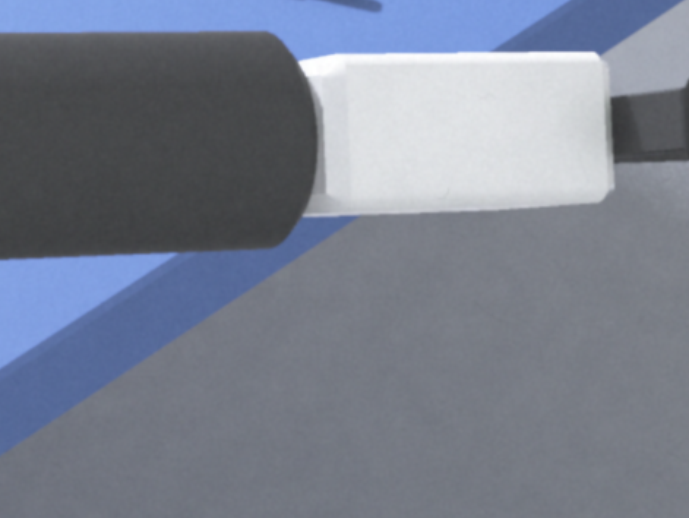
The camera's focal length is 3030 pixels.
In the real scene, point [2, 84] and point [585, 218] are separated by 162.9 cm, point to point.
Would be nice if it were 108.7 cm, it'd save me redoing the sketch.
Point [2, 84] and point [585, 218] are 162.9 cm apart.
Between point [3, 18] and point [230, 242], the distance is 36.9 cm.
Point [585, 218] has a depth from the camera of 216.4 cm.
